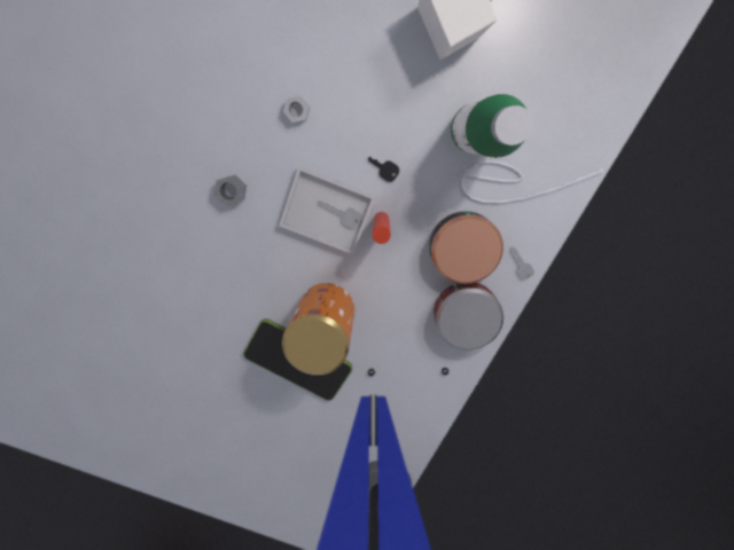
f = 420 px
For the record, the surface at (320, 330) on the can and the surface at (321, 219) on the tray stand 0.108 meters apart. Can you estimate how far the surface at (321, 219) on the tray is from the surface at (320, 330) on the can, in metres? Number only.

0.108

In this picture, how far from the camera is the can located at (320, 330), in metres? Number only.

0.332

